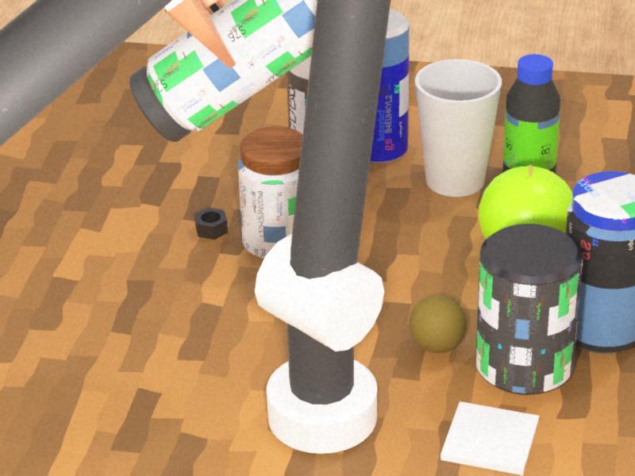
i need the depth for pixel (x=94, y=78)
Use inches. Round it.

66 inches.

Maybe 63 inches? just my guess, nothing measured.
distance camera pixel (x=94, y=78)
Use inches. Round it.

66 inches.

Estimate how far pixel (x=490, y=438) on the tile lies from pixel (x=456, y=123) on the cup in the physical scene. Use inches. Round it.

13 inches.

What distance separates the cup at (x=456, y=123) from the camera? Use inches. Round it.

57 inches.

